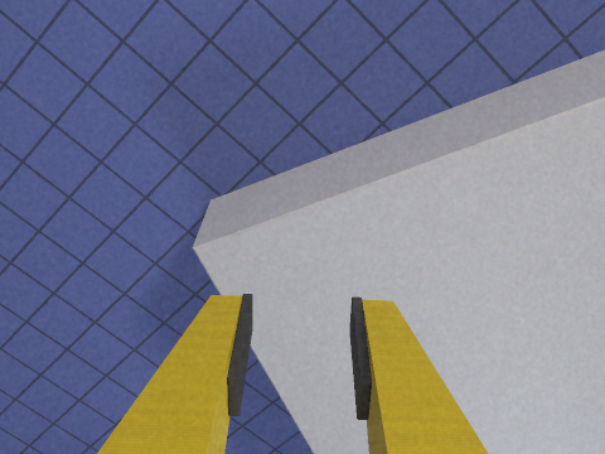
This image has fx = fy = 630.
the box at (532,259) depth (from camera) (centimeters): 19
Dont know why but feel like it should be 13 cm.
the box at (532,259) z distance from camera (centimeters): 19
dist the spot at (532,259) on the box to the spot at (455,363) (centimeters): 5
